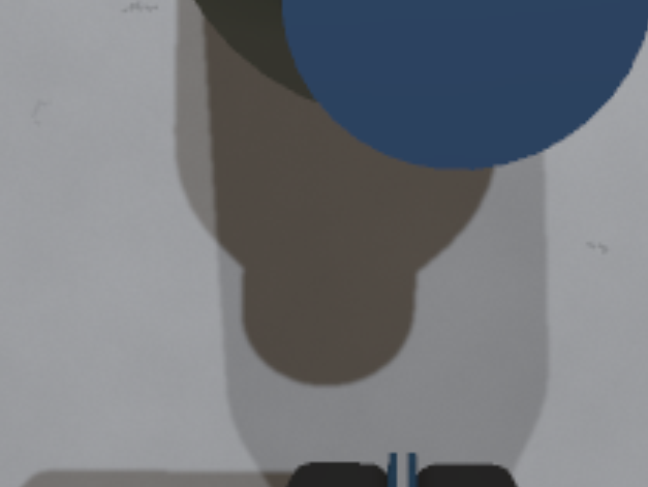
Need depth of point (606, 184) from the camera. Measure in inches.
11.7 in.
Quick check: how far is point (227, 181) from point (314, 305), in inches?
1.2 in.
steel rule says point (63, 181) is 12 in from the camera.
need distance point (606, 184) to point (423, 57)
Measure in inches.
6.9 in.
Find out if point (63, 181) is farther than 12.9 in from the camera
No.
